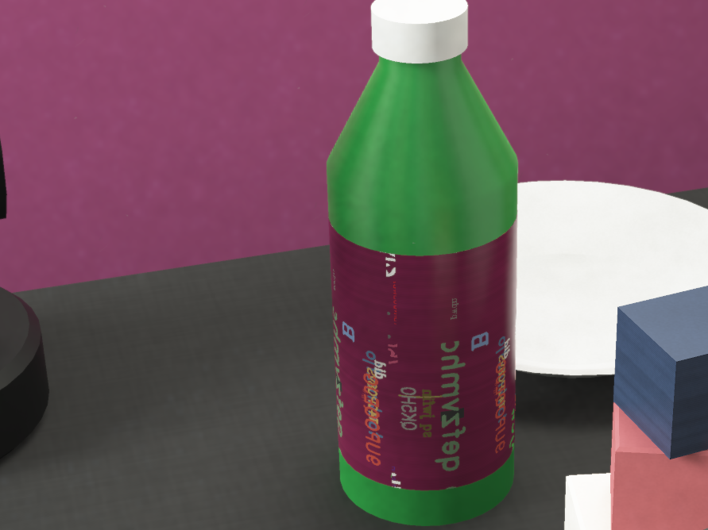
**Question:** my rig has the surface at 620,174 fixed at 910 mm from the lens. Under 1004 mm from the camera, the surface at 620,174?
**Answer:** Yes.

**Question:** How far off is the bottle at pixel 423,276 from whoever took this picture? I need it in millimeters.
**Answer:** 480 mm.

